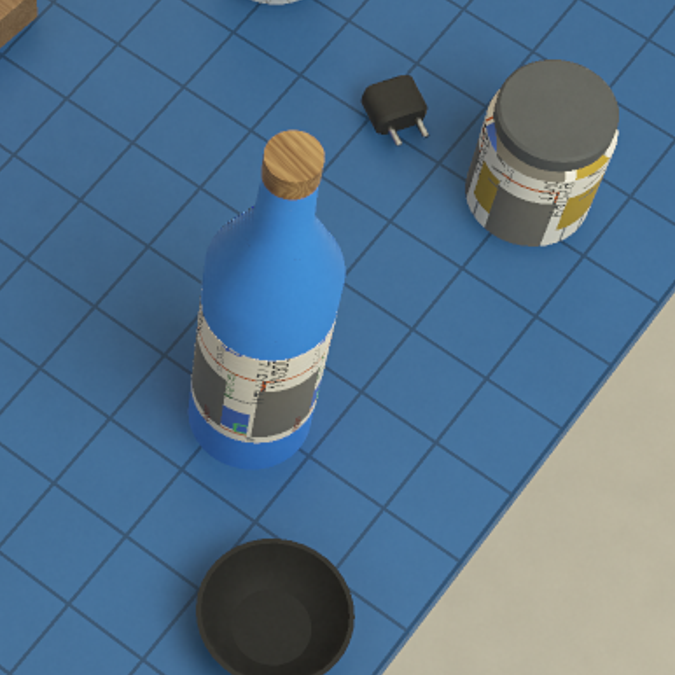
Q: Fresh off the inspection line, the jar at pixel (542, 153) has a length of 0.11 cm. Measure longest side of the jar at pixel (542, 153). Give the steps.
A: 0.11 cm can't be right, so I'll go by the picture.
Distance from the camera ≈ 134.2 cm
Edges: (513, 241), (572, 64)
Span in pixels = √((572 − 513)² + (241 − 64)²) = 187 px
Focal length ≈ 2170 px
Physical span = distance from the camera × span in pixels ÷ focal length = 134.2 × 187 ÷ 2170 = 11.6 cm
